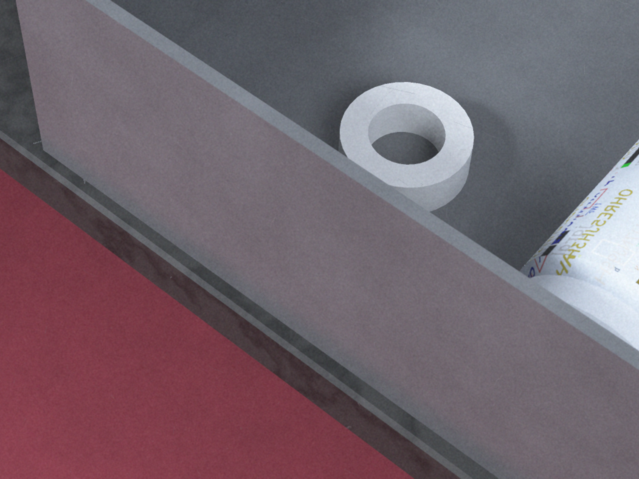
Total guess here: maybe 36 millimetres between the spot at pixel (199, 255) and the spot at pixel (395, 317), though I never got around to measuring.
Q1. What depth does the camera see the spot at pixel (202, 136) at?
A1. 584 millimetres, roughly.

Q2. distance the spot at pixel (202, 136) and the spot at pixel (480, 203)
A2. About 143 millimetres, straight-line.

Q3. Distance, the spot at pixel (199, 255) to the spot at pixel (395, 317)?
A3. Roughly 108 millimetres.

